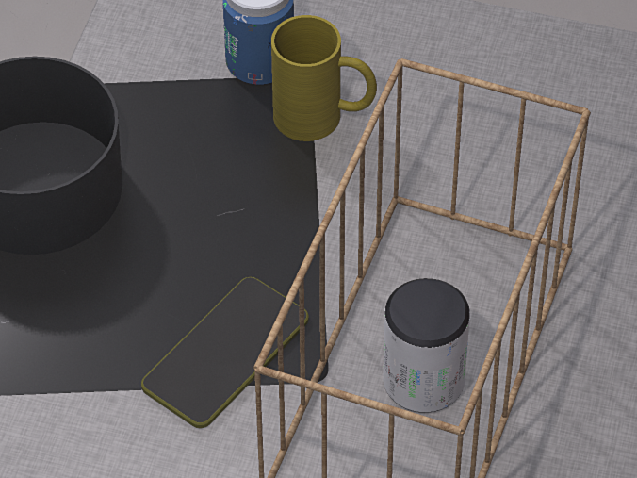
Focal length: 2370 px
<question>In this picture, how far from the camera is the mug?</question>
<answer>Approx. 2.26 m.</answer>
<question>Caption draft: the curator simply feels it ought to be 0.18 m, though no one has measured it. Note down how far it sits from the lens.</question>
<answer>Approx. 2.26 m.</answer>
